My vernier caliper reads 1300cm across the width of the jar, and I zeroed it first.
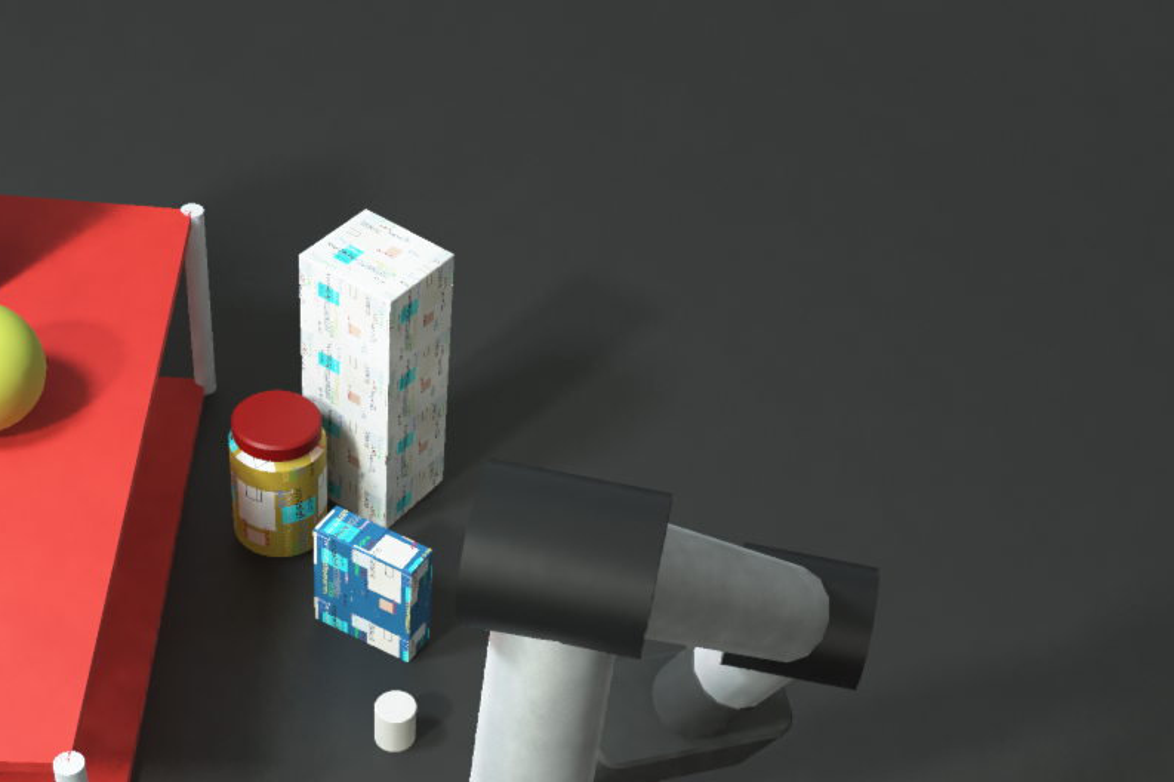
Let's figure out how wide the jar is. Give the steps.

1300cm can't be right, so I'll go by the picture.
Depth ≈ 122.7 cm
Edge pixels: (231, 473), (326, 473)
Span in the image = 326 - 231 = 95 px
Focal length ≈ 1780 px
Real span = depth · span in the image / focal length = 122.7 · 95 / 1780 = 6.5 cm
